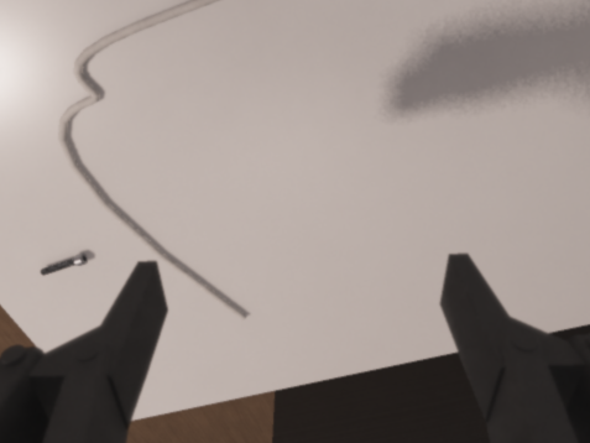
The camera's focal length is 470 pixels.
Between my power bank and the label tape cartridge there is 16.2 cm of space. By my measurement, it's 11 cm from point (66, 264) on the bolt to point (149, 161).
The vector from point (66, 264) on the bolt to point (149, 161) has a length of 11 cm.
